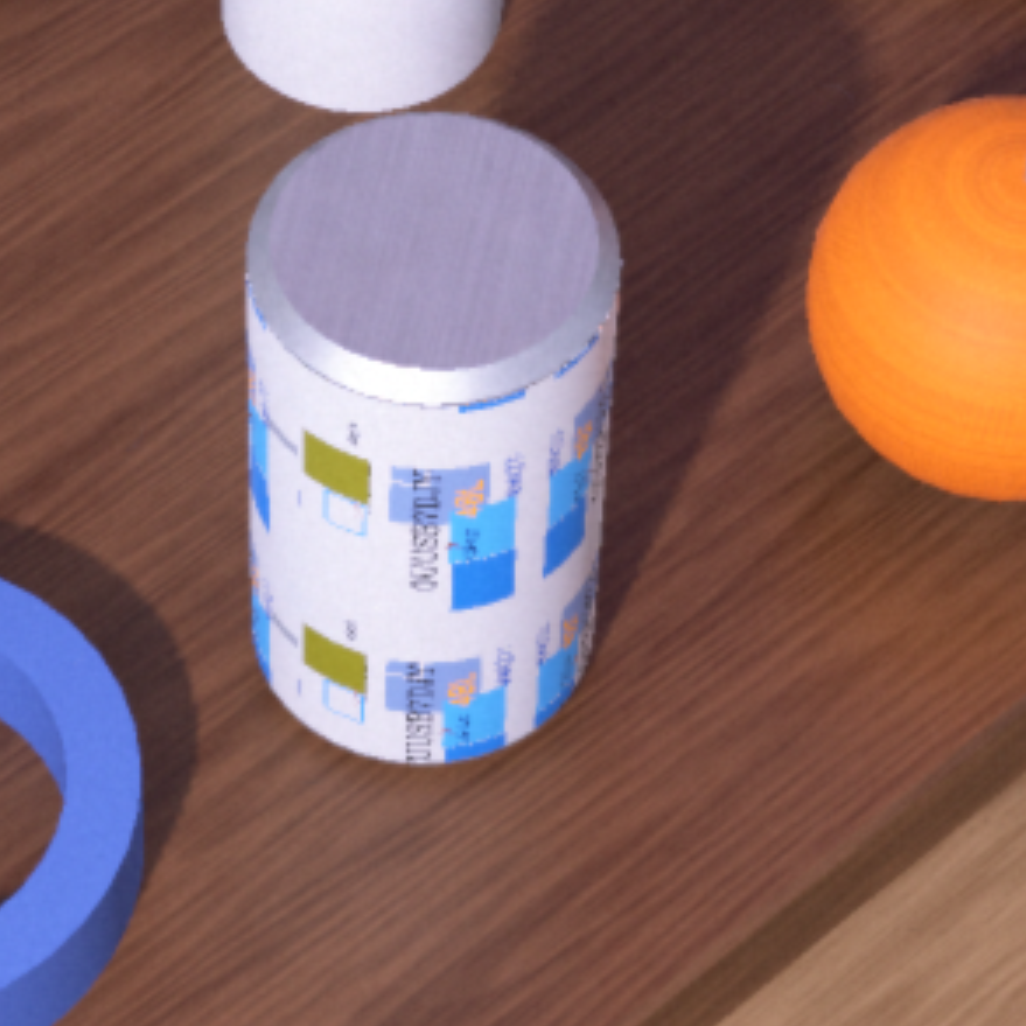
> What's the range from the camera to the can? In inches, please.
34.6 inches.
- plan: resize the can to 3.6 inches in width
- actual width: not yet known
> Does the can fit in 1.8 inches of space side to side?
No.
